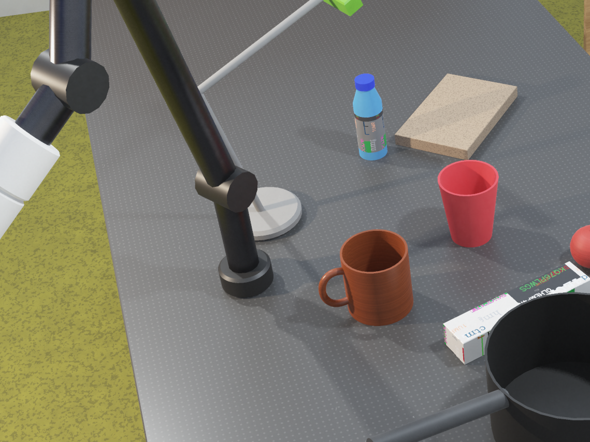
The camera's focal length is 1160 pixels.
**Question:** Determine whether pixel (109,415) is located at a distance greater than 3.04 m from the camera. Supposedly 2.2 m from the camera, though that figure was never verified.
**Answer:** No.

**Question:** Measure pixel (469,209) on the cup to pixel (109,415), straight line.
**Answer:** 1.21 m.

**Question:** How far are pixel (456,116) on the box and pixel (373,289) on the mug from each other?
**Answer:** 0.47 m.

